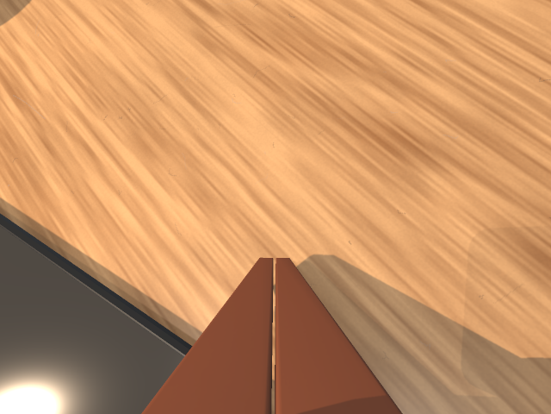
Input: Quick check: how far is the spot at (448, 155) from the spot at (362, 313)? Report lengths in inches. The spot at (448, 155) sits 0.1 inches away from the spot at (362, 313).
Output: That 0.1 inches doesn't fit this picture. I'd estimate 2.1 inches.
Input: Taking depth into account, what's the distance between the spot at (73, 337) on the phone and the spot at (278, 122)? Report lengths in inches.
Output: Approx. 3.6 inches
